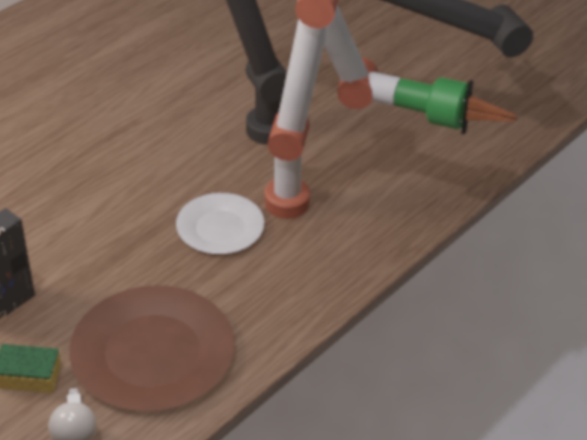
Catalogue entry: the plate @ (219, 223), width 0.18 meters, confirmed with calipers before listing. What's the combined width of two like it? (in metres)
It works out to 0.36 meters.
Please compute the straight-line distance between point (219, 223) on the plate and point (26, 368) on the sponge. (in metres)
Straight line: 0.55 meters.
